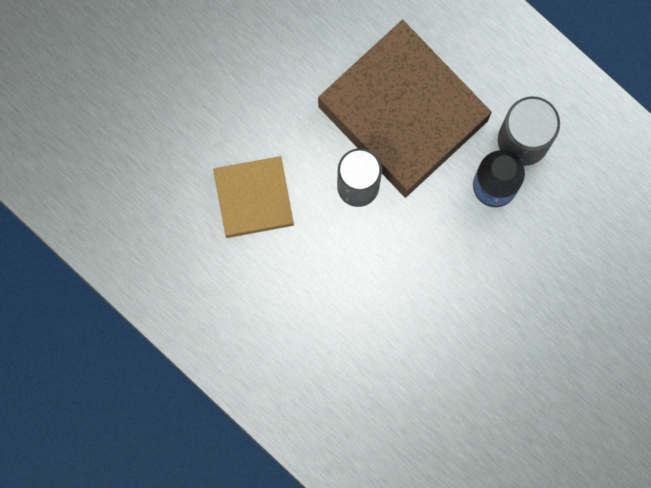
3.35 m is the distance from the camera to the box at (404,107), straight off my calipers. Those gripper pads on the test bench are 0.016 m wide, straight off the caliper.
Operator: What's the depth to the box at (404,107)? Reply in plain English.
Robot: The stated value is 3.35 m.
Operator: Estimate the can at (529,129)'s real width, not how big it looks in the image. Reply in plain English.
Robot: 0.08 m wide.
